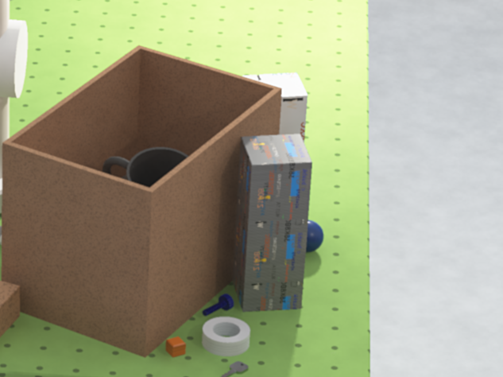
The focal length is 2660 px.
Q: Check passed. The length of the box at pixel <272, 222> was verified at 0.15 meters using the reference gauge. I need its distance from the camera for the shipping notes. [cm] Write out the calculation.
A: True span = 15.0 cm, as given
Edge pixels: (267, 310), (277, 135)
Span in pixels = √((277 − 267)² + (310 − 135)²) = 175 px
Depth = focal length × true span / span in pixels = 2660 × 15.0 / 175 = 228.0 cm
